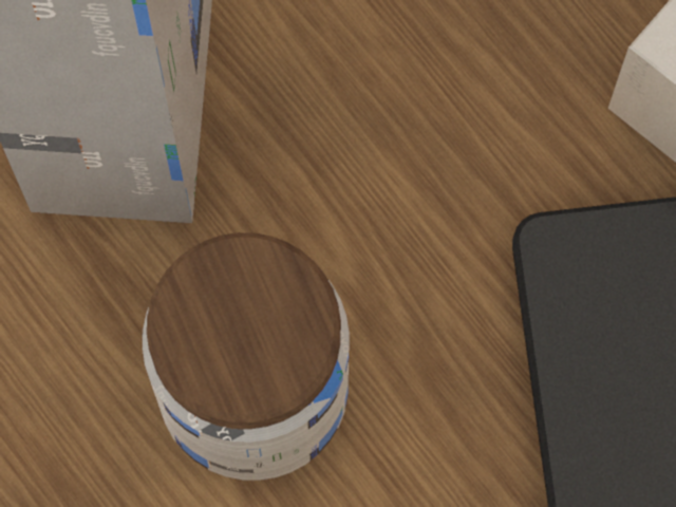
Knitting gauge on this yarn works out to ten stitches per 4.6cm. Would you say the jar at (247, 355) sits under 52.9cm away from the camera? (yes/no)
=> no
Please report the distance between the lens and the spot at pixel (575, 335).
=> Roughly 83.5cm.
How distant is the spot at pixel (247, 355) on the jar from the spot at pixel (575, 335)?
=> Around 13.7cm, point to point.
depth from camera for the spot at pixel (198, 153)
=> About 85.5cm.
